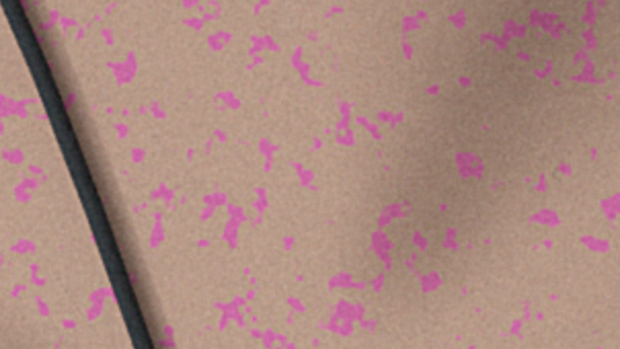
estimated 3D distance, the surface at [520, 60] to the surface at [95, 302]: 0.101 metres.
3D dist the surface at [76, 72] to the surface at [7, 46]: 0.015 metres.
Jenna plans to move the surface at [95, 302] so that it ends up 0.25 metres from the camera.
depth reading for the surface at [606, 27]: 0.224 metres.
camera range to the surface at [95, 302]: 0.23 metres.
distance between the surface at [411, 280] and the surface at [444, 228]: 0.013 metres.
